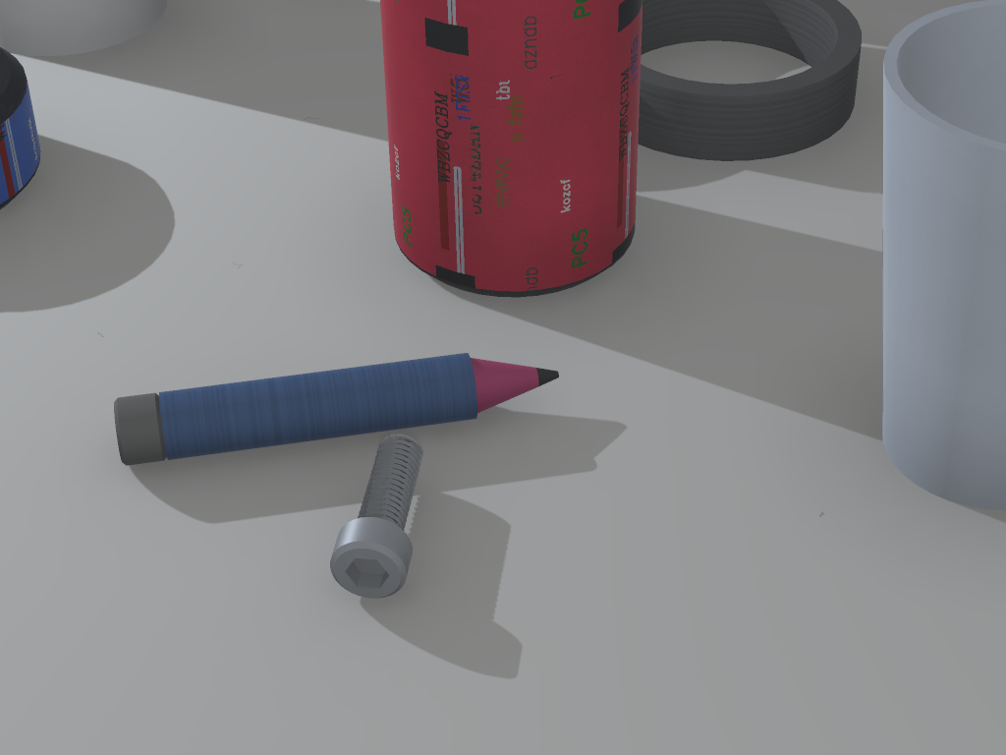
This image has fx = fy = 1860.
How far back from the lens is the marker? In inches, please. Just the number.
19.1
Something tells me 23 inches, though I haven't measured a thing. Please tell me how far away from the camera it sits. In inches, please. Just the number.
19.1
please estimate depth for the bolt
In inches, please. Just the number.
17.4
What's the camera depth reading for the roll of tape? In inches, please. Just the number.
23.4
